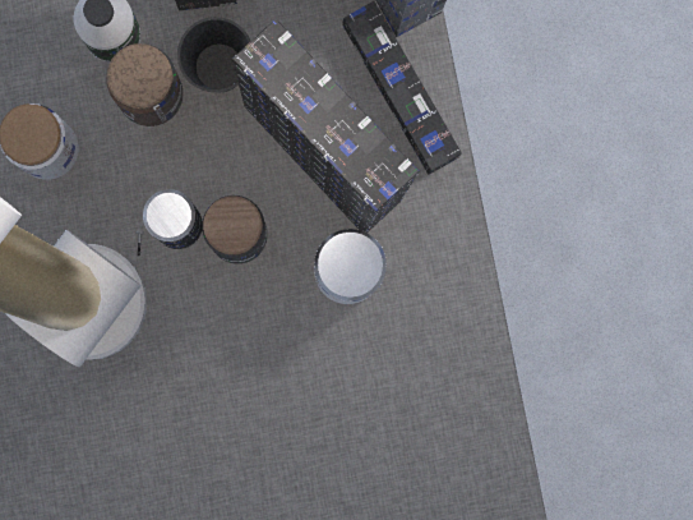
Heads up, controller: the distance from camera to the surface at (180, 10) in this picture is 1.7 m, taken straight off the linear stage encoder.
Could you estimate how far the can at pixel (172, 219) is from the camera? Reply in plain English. 1.57 m from the camera.
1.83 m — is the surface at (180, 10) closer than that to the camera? Yes
